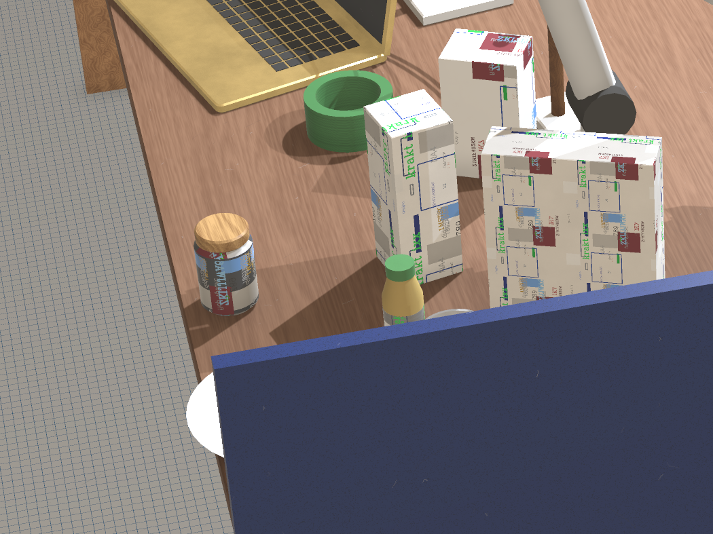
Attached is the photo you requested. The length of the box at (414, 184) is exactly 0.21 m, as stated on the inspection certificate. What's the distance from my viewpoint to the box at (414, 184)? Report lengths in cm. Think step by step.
True span ~ 21.0 cm (as stated)
Edges: (406, 94), (422, 283)
Span in pixels = sqrt((422 - 406)**2 + (283 - 94)**2) = 190 px
Focal length ~ 3000 px
Depth = focal length * true span / span in pixels = 3000 * 21.0 / 190 = 331.6 cm
